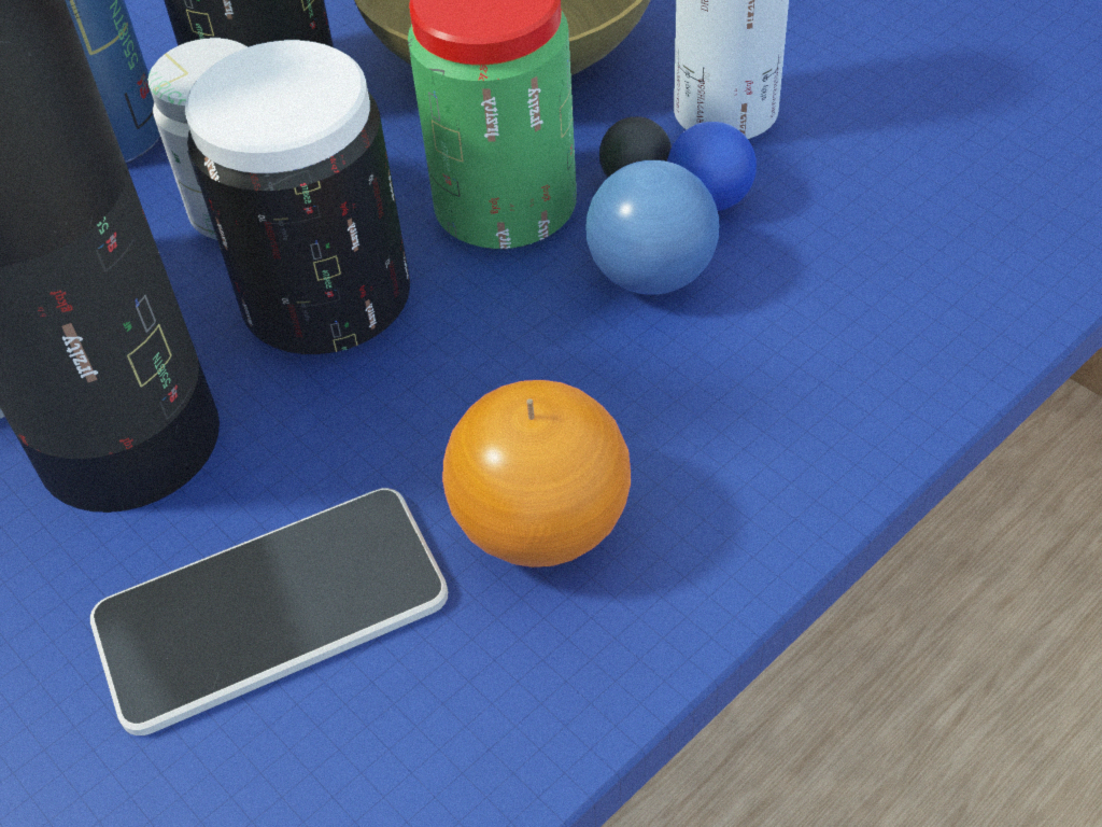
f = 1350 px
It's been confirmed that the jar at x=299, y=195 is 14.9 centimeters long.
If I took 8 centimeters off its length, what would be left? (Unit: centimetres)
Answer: 6.9
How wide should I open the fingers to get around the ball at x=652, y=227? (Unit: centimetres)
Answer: 6.4
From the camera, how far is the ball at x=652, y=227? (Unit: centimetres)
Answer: 64.7
